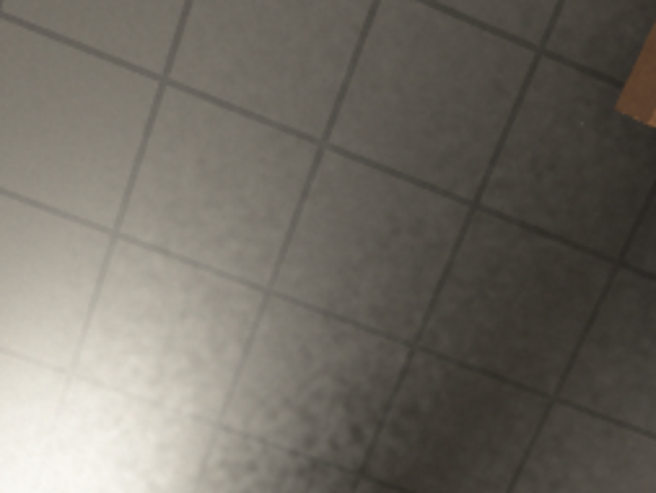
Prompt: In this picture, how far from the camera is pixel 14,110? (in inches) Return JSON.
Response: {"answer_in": 9.3}

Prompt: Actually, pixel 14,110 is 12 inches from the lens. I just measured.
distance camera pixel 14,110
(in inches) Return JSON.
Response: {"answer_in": 12}

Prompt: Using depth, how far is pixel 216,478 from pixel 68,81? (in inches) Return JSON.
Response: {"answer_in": 5.6}

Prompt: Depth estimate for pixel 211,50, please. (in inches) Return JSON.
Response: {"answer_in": 11.6}

